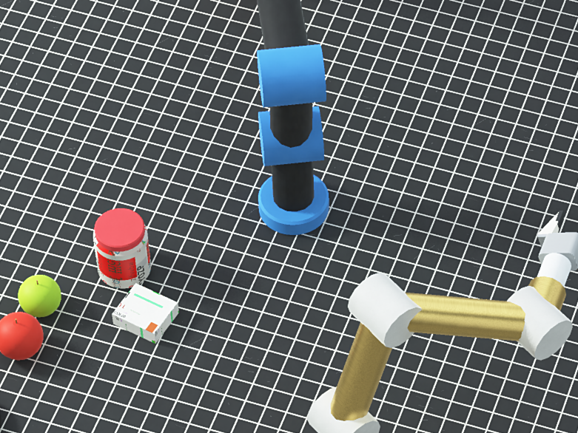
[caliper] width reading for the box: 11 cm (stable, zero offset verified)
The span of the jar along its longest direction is 17 cm.
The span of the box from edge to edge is 11 cm.
